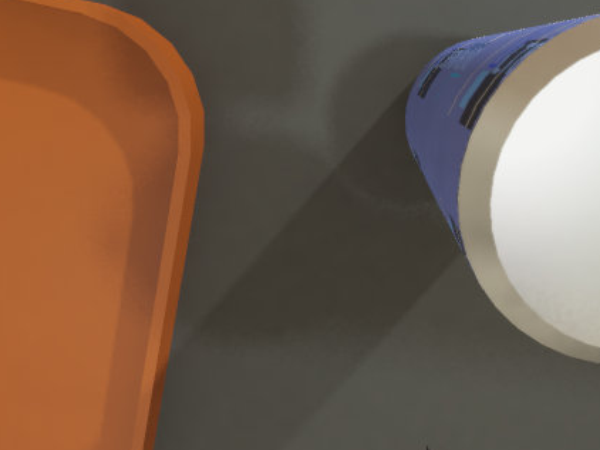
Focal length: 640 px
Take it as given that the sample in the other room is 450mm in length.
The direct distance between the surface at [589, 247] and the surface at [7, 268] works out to 213mm.
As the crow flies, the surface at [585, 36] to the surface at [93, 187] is 185mm.
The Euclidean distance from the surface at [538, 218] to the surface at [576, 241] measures 6mm.
